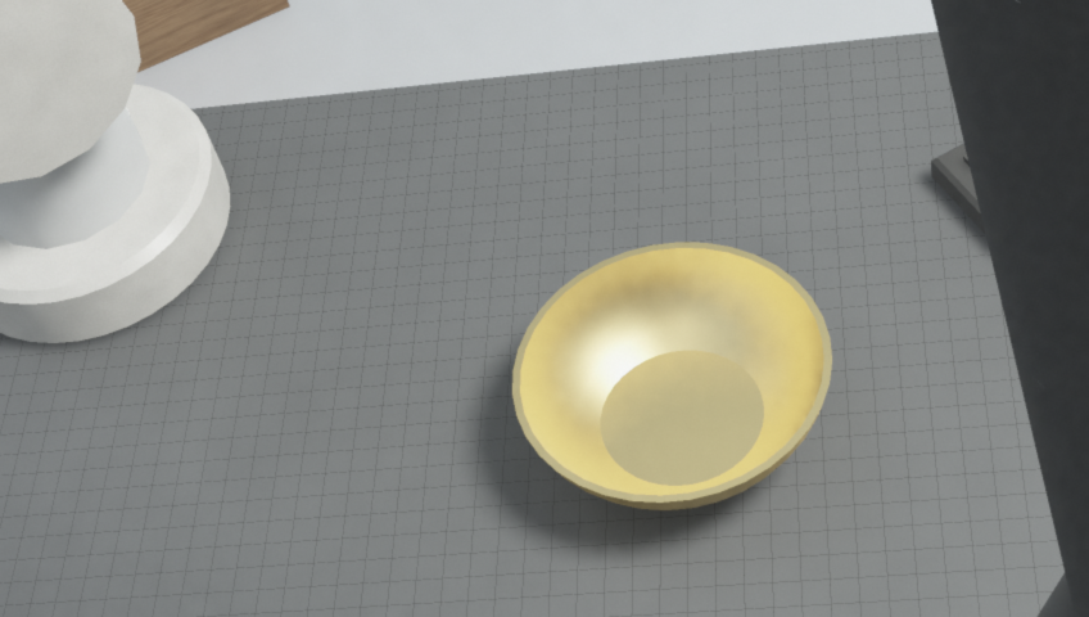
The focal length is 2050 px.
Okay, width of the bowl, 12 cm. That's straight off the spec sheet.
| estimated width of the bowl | 12 cm |
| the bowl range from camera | 81 cm |
